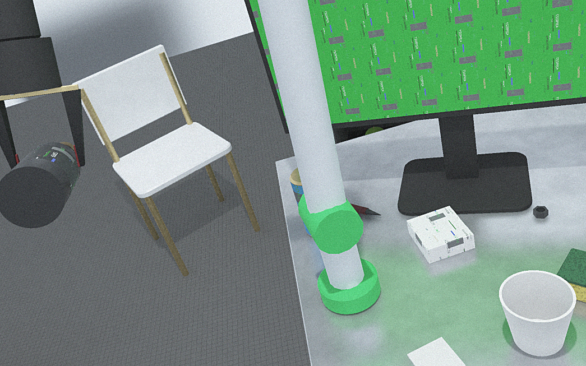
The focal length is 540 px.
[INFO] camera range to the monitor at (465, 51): 32.7 inches.
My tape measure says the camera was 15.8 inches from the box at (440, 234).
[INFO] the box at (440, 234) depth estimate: 15.8 inches.
